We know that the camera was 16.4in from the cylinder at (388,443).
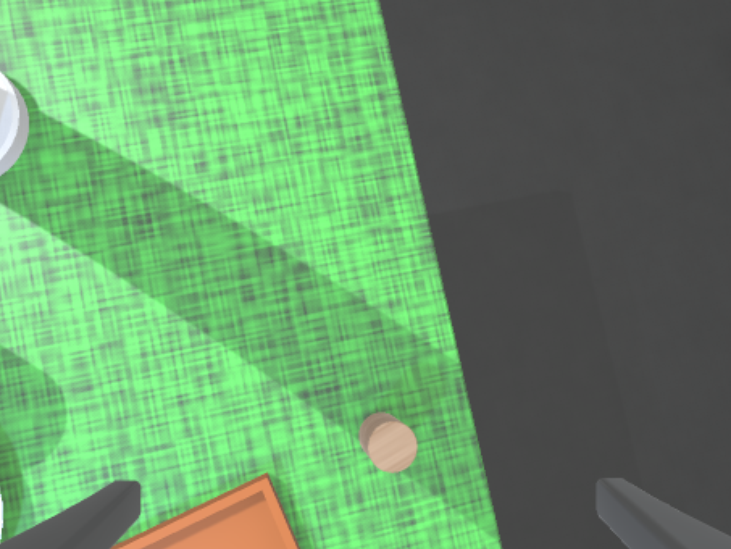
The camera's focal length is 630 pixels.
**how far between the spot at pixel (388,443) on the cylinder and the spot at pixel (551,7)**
46.6in

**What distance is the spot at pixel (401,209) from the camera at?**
19.2in

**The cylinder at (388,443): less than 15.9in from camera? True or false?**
false

